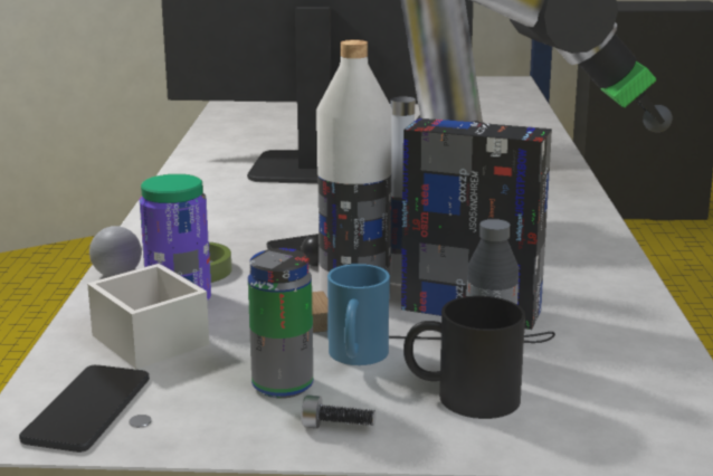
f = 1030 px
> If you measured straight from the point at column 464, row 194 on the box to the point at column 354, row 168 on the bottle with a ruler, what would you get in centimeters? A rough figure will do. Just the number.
13
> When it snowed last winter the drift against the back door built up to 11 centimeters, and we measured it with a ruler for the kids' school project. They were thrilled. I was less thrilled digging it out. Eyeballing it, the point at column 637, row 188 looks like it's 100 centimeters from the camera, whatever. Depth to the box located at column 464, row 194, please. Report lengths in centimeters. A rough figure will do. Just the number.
115
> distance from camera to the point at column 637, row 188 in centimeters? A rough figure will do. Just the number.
395
